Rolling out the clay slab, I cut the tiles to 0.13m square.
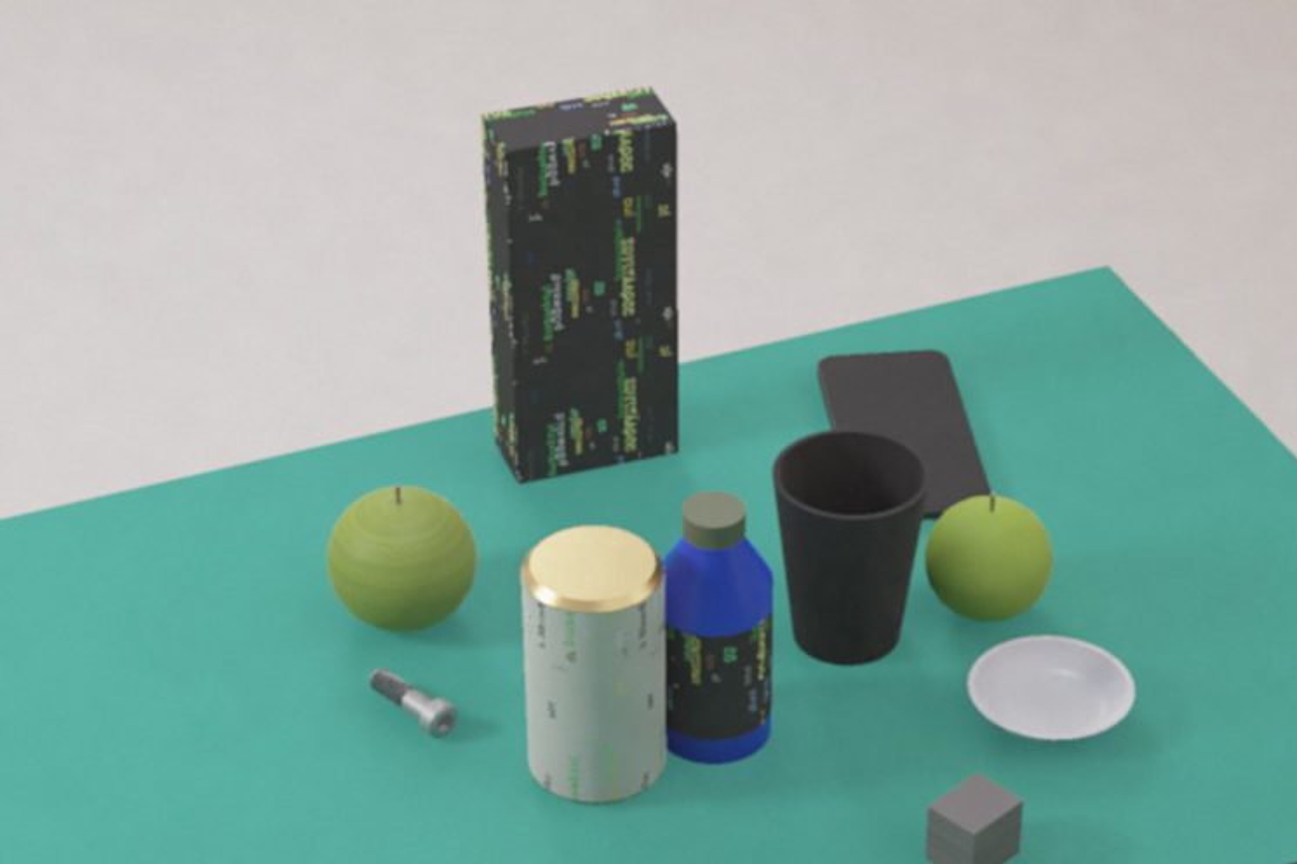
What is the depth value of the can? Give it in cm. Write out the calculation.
True size ≈ 6.4 cm
Edges: (526, 665), (664, 665)
Apparent size = 664 - 526 = 138 px
Focal length ≈ 3500 px
Distance = focal length · true size / apparent size = 3500 · 6.4 / 138 = 162.3 cm
